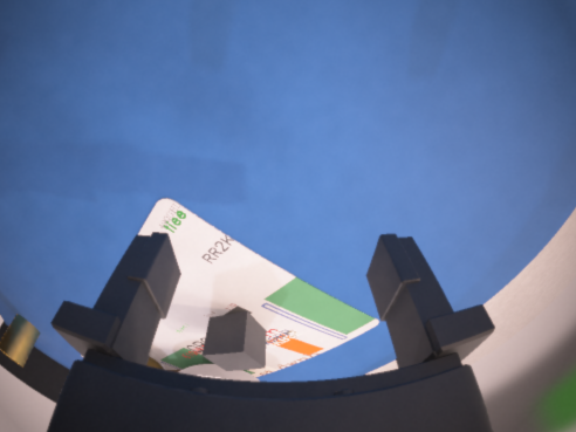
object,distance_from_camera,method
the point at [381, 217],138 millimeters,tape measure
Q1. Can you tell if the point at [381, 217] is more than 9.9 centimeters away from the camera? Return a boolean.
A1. True

